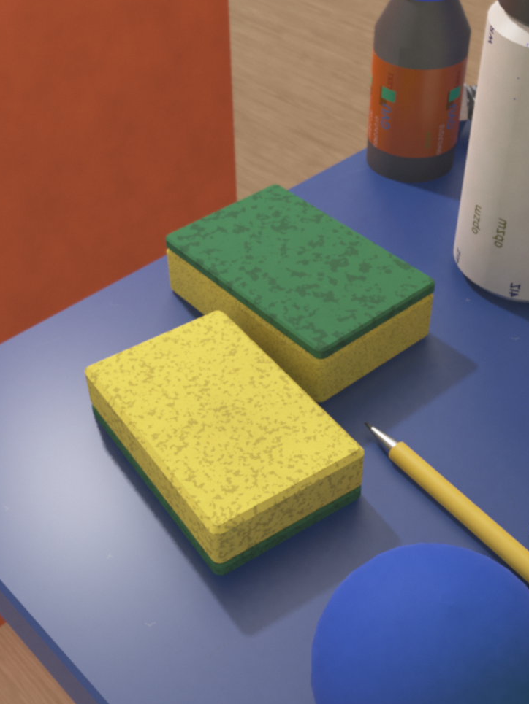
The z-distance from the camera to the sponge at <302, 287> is 38.3 cm.
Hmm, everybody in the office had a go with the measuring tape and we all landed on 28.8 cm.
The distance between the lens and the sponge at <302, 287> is 28.8 cm.
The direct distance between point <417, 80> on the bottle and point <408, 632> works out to 23.2 cm.
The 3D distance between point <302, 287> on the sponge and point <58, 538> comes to 10.4 cm.
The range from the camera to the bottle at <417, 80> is 34.4 cm.
